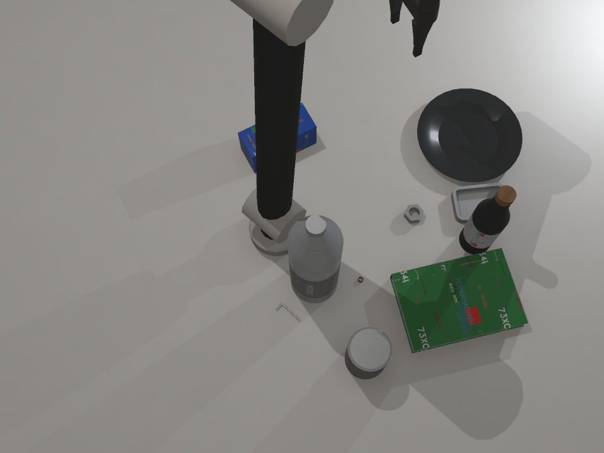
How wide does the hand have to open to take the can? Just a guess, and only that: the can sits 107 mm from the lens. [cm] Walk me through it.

Depth ~ 115.5 cm
Endpoints: (348, 343), (387, 363)
Span in the image = sqrt((387 - 348)**2 + (363 - 343)**2) = 44 px
Focal length ~ 700 px
Physical span = depth * span in the image / focal length = 115.5 * 44 / 700 = 7.3 cm
